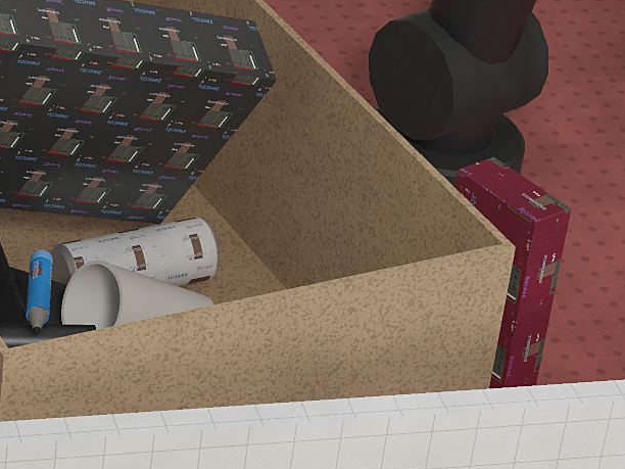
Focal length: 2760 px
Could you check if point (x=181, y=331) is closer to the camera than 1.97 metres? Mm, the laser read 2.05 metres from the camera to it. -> no
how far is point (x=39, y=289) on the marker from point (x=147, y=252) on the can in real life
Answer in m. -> 0.25 metres
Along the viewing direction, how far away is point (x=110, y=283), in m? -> 2.37 metres
